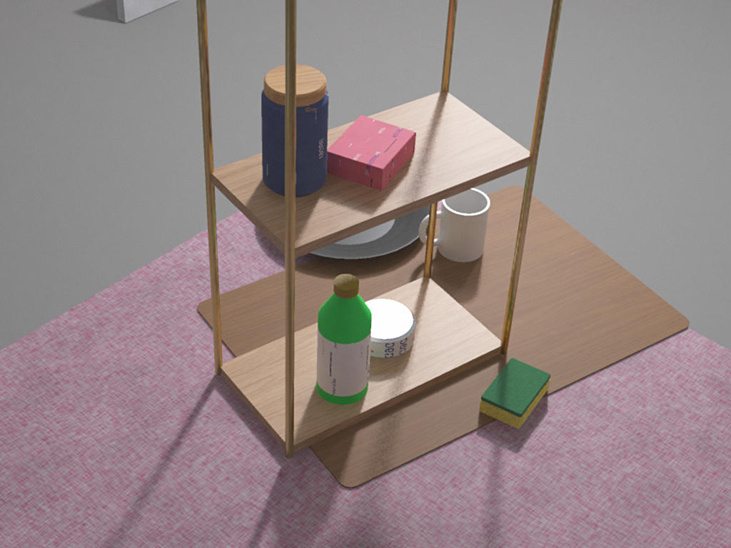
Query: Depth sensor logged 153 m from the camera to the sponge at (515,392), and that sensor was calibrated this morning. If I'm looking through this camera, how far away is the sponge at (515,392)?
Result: It looks closer to 153 cm, so I'd double-check that 153 m.
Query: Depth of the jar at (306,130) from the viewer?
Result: 128 cm
